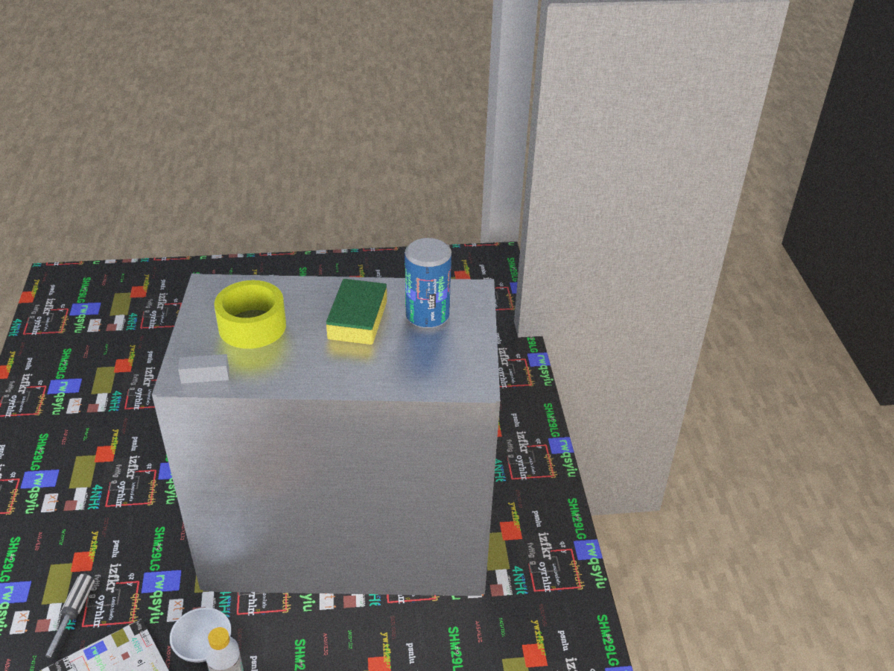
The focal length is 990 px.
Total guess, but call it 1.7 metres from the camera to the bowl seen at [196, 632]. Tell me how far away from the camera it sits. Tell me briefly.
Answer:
Somewhere near 1.58 metres.
